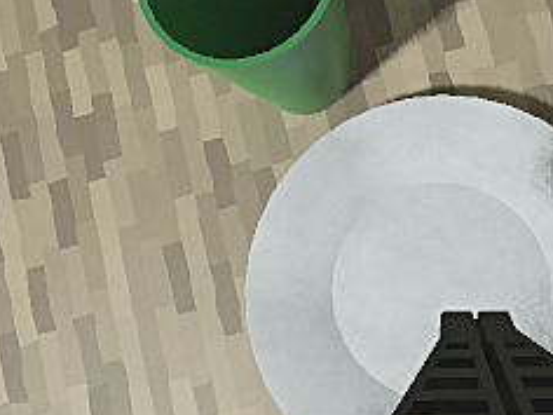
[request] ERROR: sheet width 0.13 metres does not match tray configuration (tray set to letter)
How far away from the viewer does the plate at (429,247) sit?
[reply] 0.224 metres.
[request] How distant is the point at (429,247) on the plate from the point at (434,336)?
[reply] 0.045 metres.
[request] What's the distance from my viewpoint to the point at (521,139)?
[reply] 0.206 metres.
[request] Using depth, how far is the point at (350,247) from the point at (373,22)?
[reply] 0.124 metres.
